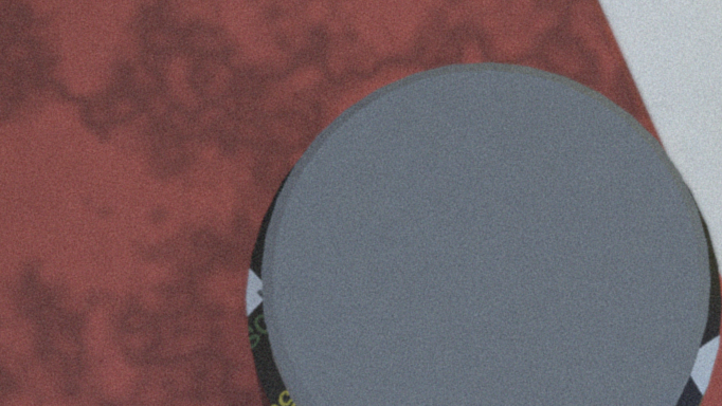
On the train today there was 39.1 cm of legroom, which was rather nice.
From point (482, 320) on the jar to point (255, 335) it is 4.4 cm.
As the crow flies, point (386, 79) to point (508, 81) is 14 cm.
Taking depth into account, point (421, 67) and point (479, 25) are 1.5 cm apart.
